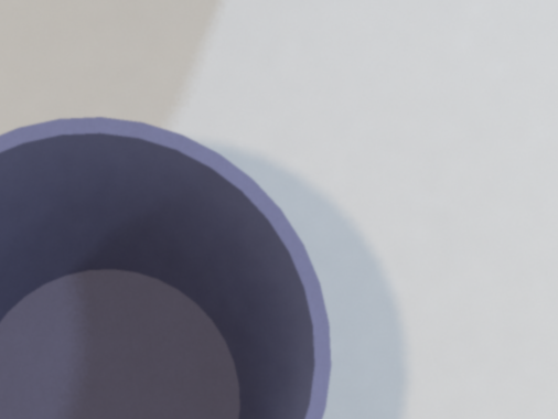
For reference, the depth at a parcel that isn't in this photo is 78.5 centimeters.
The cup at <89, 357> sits 73.4 centimeters from the camera.
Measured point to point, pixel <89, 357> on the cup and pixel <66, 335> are 0.7 centimeters apart.
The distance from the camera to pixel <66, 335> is 73.5 centimeters.
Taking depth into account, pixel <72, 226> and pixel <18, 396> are 4.7 centimeters apart.
